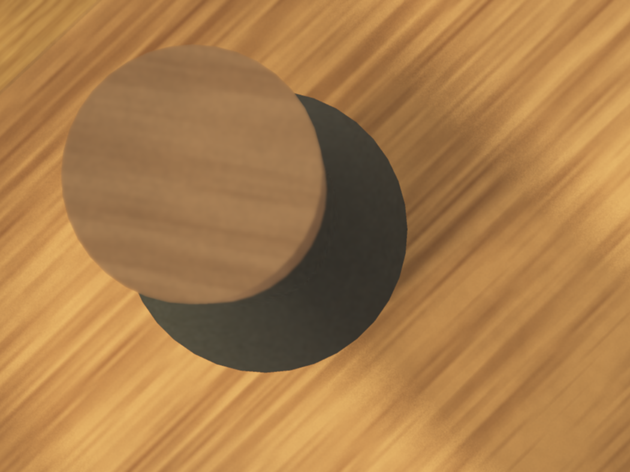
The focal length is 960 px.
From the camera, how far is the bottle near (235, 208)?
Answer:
approx. 11.1 cm
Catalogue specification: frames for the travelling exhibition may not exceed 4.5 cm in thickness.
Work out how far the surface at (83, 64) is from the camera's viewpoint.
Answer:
approx. 34.9 cm
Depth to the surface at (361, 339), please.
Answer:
approx. 33.9 cm
